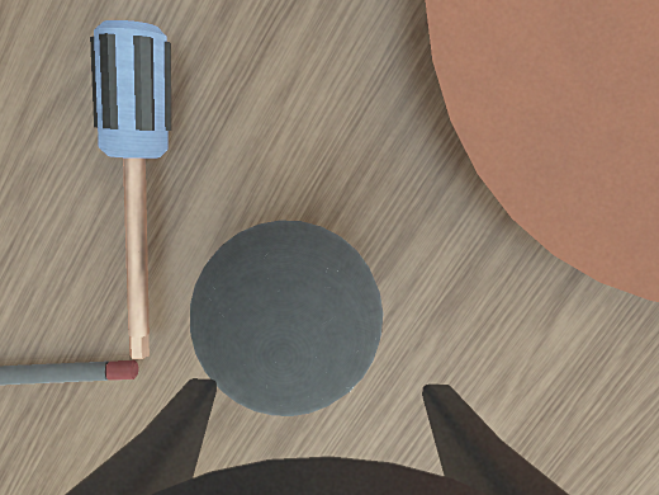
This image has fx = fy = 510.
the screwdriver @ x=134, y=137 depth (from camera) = 17.8cm.
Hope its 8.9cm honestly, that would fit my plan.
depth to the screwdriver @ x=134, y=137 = 17.8cm.
